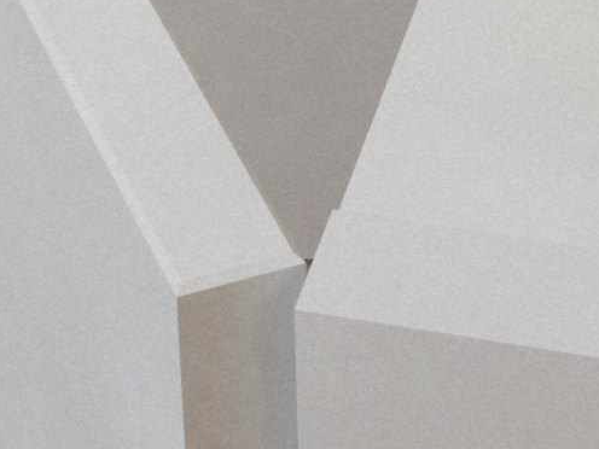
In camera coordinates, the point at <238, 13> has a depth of 828 mm.
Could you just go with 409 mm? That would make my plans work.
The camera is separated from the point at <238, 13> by 828 mm.
